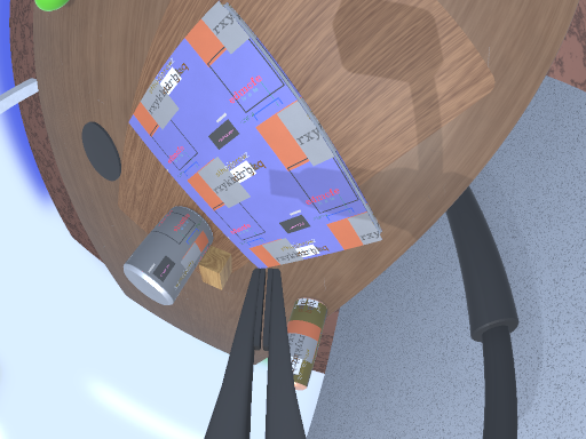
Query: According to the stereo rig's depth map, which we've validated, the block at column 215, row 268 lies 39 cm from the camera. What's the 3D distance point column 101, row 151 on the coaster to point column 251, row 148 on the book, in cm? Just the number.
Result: 33.7
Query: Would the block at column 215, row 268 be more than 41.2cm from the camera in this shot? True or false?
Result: False.
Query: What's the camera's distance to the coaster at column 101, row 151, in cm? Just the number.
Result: 33.5
